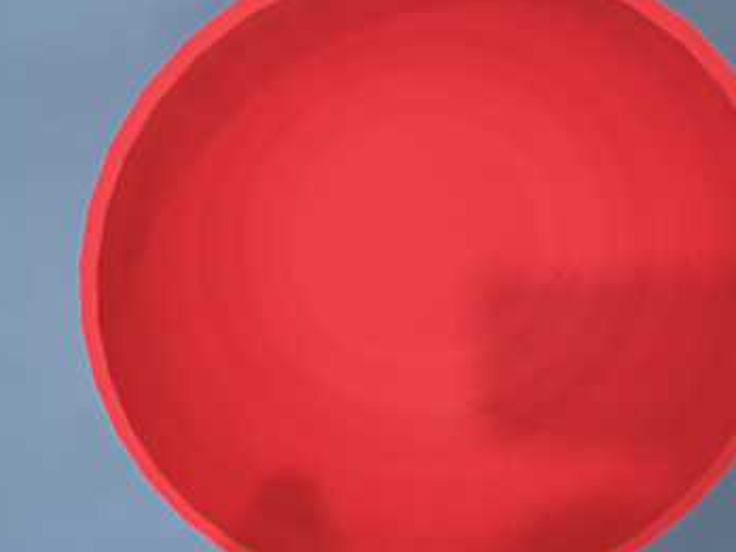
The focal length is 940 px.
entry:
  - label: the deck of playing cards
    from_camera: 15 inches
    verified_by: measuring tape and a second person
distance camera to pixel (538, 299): 8 inches
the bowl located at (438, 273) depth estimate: 8 inches
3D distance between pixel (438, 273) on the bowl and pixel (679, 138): 2 inches
